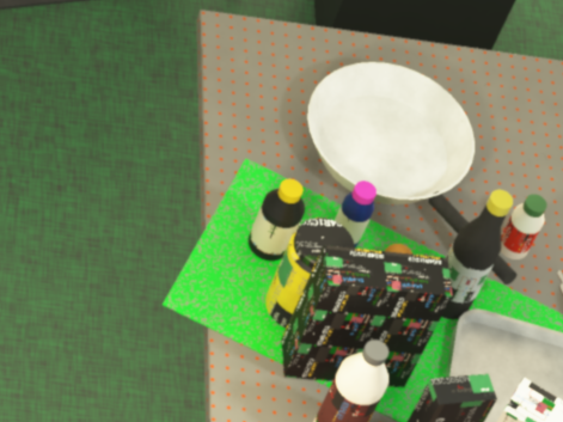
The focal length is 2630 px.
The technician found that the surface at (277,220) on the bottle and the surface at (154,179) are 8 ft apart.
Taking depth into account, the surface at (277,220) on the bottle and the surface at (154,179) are 8 ft apart.
